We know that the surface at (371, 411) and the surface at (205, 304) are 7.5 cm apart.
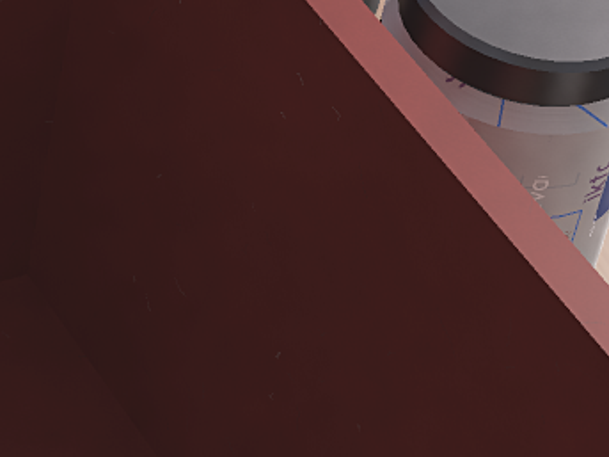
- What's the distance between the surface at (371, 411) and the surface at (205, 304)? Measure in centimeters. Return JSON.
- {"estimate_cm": 7.5}
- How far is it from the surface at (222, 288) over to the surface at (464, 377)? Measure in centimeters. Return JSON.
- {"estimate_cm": 10.5}
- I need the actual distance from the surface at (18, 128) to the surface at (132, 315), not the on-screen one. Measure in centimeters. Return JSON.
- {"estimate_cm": 5.8}
